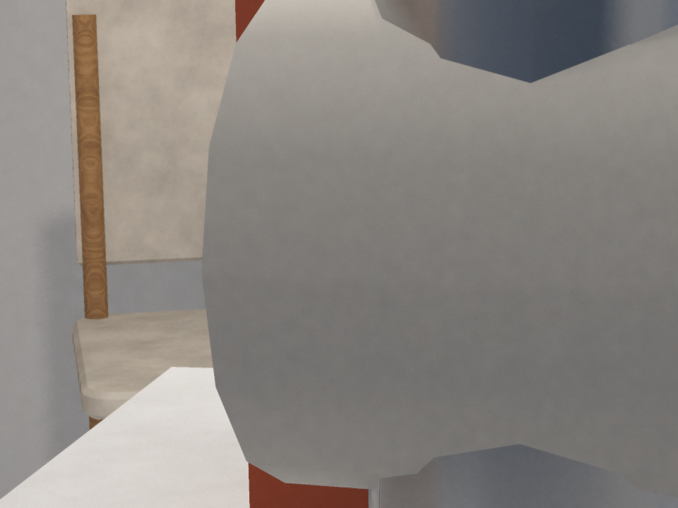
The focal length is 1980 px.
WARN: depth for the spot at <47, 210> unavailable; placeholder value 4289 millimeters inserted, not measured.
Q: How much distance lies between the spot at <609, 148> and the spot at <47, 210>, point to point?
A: They're about 2749 millimeters apart.
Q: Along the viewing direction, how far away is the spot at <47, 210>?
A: Around 2990 millimeters.
